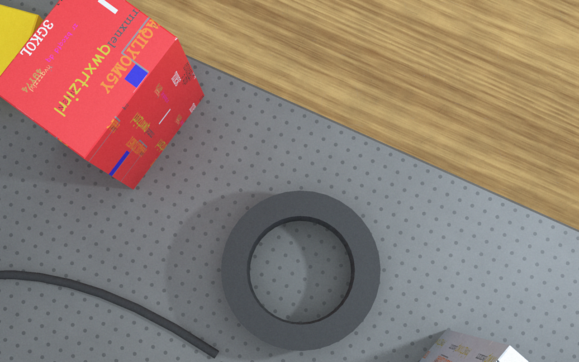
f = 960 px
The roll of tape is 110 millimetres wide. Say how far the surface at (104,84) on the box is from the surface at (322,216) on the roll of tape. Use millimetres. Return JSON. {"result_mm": 190}
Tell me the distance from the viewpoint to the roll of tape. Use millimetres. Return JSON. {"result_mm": 666}
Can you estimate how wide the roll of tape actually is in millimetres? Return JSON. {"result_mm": 110}
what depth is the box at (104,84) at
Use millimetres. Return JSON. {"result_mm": 555}
